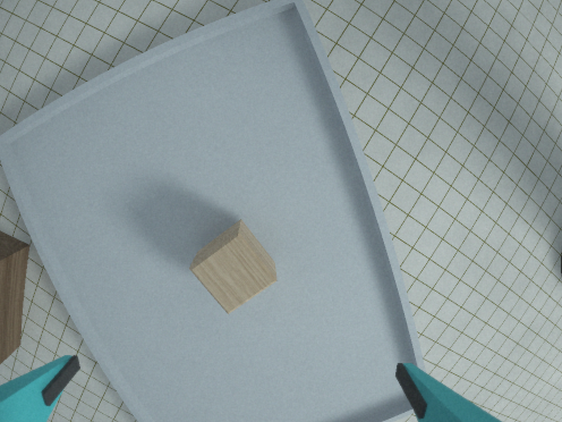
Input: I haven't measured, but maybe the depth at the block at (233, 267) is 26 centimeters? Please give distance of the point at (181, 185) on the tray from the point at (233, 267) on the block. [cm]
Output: I get 6.1 centimeters.
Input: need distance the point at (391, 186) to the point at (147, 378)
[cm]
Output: Roughly 21.4 centimeters in a straight line.
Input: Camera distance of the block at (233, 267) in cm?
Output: I'd say 19.1 centimeters.
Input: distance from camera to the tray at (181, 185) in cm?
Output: Approximately 21.5 centimeters.
